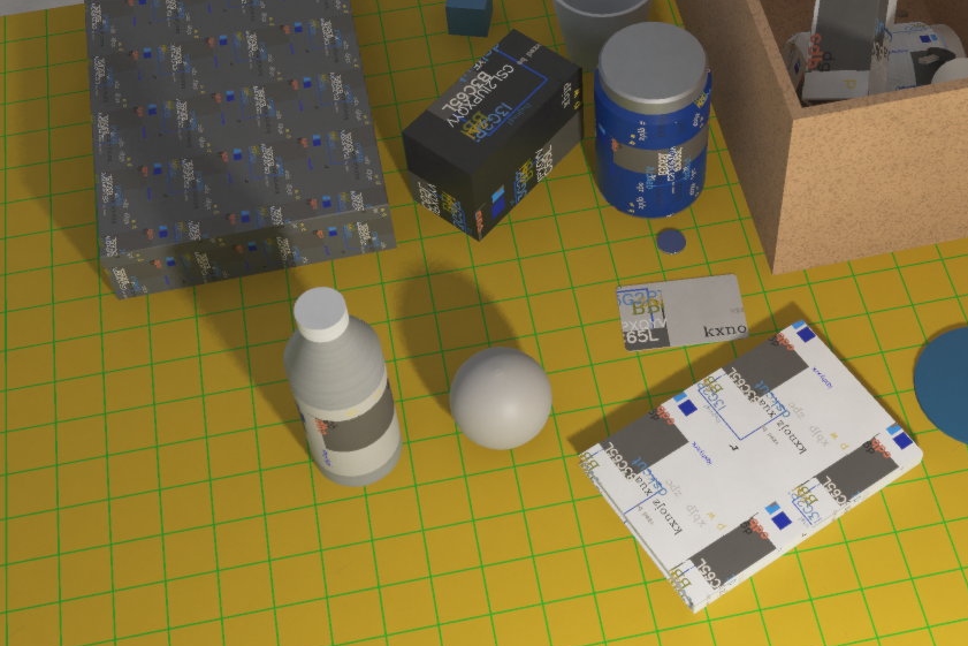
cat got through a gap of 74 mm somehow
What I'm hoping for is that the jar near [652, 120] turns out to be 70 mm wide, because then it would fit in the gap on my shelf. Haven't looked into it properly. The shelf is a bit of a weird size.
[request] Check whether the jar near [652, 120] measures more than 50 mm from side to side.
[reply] yes
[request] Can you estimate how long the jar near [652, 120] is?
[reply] Probably 143 mm.
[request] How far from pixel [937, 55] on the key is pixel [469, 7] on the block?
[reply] Straight line: 367 mm.
